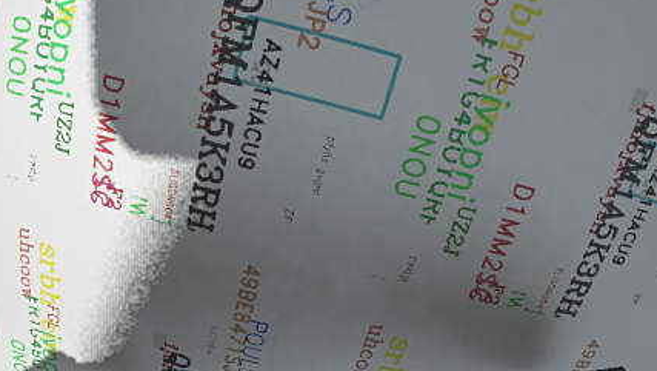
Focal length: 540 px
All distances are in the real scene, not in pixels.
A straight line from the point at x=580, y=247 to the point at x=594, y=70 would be 1.4 inches long.
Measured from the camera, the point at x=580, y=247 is 3.8 inches away.
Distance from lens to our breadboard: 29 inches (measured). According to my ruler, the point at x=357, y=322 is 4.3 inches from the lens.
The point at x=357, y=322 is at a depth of 4.3 inches.
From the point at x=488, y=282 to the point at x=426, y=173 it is 1.1 inches.
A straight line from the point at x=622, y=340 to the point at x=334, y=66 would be 3.6 inches long.
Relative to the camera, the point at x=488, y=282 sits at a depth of 4.1 inches.
